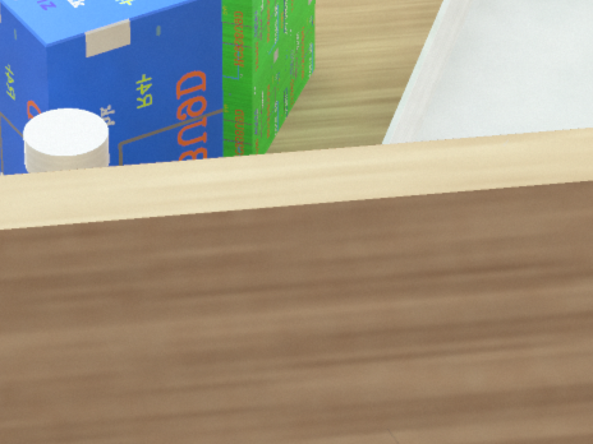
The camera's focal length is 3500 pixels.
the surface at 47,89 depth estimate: 129 cm.
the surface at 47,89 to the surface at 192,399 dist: 53 cm.
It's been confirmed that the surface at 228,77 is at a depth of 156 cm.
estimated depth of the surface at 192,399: 77 cm.
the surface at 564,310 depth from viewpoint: 77 cm.
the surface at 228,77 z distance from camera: 156 cm.
